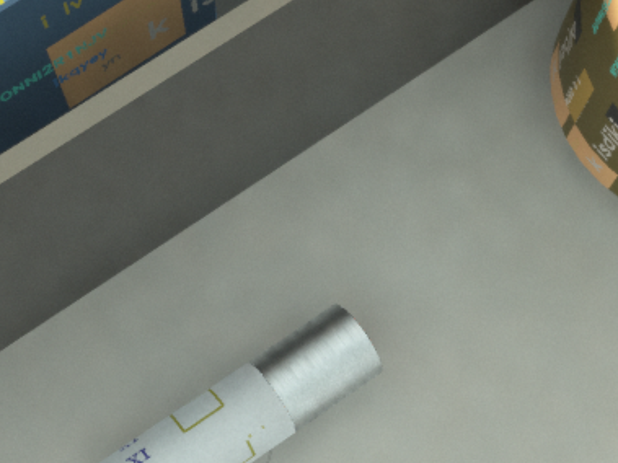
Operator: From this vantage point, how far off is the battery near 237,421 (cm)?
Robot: About 26.3 cm.
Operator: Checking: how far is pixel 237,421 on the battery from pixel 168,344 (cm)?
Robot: About 3.2 cm.
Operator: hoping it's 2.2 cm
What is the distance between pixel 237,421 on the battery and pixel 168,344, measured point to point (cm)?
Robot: About 3.2 cm.
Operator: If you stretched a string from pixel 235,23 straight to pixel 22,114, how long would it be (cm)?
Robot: About 6.6 cm.
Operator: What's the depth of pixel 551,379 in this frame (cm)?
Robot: About 28.8 cm.
